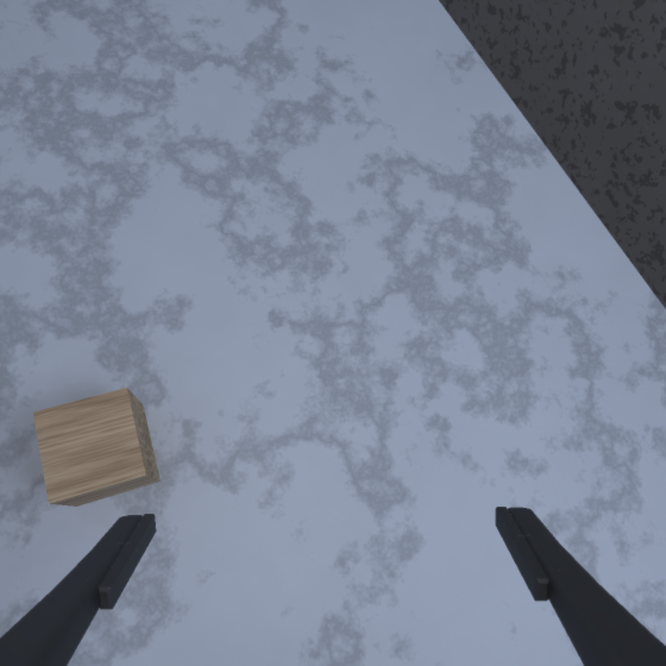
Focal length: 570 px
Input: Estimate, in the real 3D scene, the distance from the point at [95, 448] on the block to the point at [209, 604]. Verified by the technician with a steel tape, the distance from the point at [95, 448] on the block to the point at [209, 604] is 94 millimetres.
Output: It's 94 millimetres.
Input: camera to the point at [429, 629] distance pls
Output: The depth is 283 millimetres.
